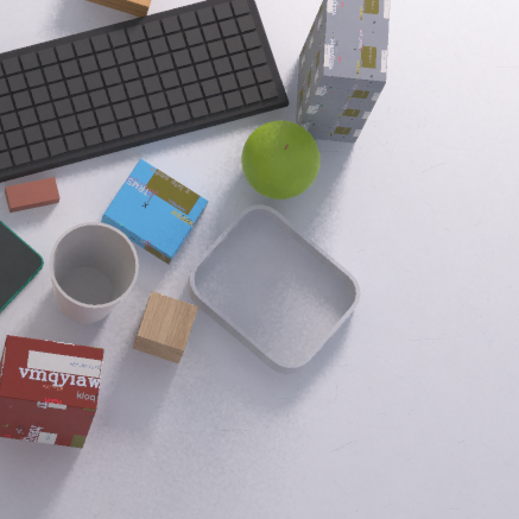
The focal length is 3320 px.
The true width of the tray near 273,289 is 0.15 m.
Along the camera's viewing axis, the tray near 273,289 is 3.37 m out.
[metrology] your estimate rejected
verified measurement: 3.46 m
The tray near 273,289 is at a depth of 3.46 m.
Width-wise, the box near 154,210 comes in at 0.09 m.
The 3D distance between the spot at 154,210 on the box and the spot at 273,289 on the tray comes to 0.15 m.
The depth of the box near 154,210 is 3.44 m.
